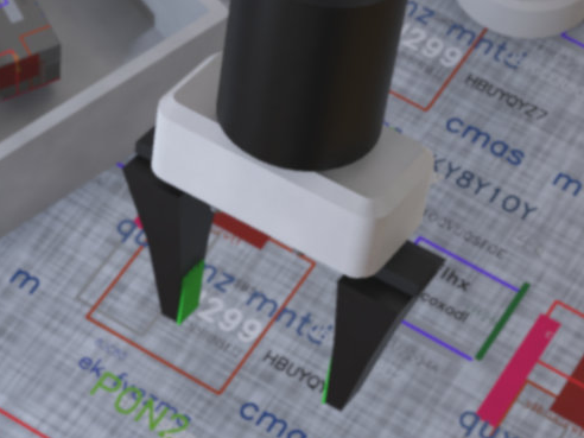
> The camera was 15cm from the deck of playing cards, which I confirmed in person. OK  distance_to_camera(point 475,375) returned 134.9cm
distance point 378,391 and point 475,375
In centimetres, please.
6.1cm.
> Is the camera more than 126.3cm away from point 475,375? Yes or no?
Yes.
